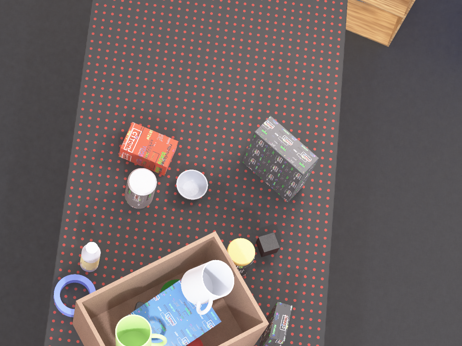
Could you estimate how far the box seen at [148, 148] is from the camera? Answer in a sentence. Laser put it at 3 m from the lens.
No need to estimate: it's 3 m.
